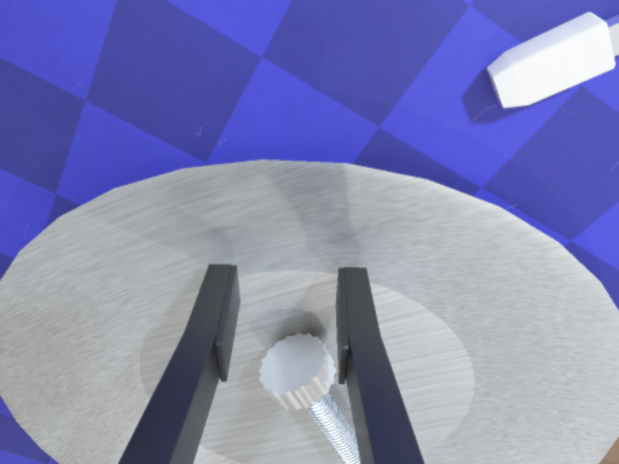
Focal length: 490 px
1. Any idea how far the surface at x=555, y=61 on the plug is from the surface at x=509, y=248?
Around 5.6 centimetres.
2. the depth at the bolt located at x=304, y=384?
Around 18.5 centimetres.
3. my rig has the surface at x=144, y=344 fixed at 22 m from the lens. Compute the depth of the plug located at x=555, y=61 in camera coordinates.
Around 12.7 centimetres.
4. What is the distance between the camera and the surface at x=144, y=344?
About 21.8 centimetres, going by the photo. Is 22 m a typo?
